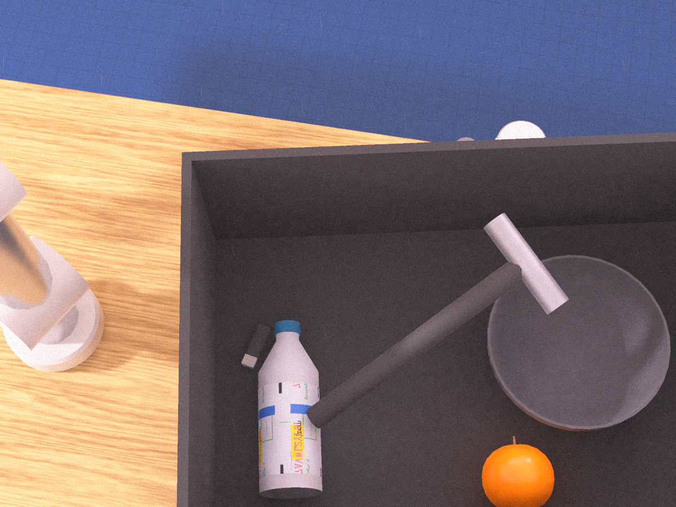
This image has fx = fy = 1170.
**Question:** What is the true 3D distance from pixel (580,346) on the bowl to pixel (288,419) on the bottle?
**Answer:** about 1.2 ft

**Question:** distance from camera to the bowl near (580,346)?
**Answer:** about 4.4 ft

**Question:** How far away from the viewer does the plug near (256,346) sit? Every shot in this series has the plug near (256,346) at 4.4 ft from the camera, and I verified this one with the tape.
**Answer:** 4.4 ft

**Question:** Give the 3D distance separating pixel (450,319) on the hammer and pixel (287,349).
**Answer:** about 0.7 ft

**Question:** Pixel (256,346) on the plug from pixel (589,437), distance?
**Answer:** about 1.3 ft

